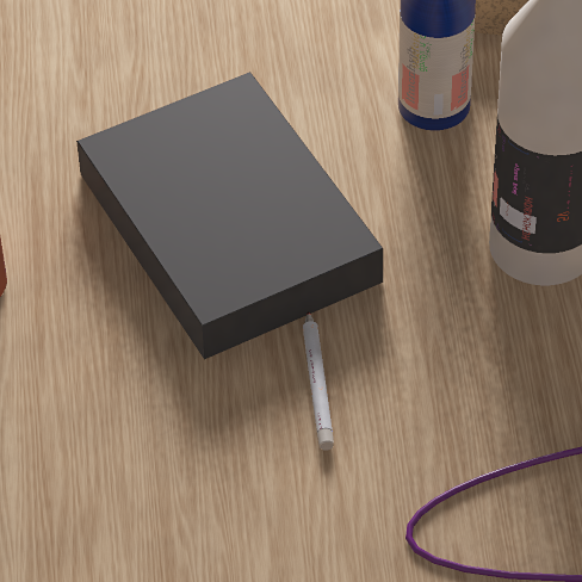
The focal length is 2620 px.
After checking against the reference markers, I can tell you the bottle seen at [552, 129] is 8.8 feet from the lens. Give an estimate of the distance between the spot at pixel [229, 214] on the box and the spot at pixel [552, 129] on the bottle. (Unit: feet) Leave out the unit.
1.3
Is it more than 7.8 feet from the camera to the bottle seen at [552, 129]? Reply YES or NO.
YES
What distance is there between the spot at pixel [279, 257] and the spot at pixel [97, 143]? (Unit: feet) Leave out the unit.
0.9
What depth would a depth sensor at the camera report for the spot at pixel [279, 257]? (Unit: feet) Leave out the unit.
9.3
